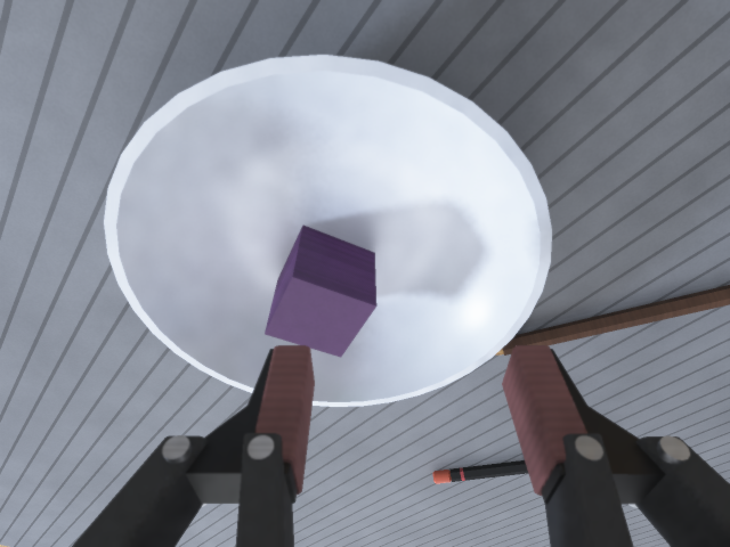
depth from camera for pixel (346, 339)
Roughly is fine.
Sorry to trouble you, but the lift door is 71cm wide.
13cm

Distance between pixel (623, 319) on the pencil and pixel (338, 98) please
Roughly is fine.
14cm

